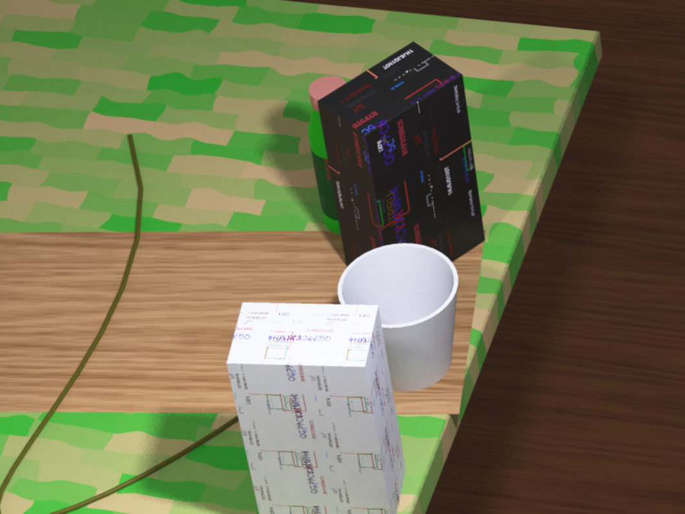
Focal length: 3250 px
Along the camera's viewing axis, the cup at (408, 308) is 2.49 m out.
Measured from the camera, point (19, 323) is 2.58 m away.
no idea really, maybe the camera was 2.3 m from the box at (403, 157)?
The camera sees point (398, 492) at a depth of 2.38 m.
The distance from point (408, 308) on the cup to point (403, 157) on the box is 0.12 m.
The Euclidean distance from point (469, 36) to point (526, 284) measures 0.71 m.
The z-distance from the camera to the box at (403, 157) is 2.46 m.
